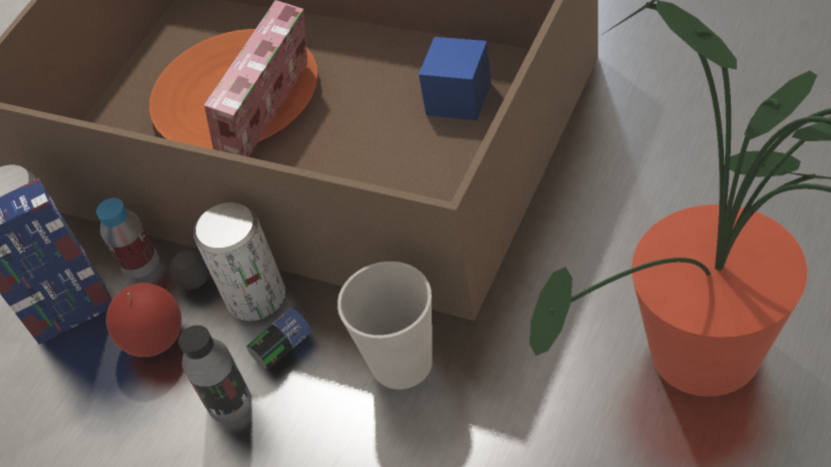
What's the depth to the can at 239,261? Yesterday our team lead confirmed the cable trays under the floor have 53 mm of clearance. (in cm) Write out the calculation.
Real size ≈ 6.4 cm
Edge pixels: (211, 274), (269, 248)
Apparent size = √((269 − 211)² + (274 − 248)²) = 64 px
Focal length ≈ 1070 px
Depth = focal length × real size / apparent size = 1070 × 6.4 / 64 = 107.0 cm
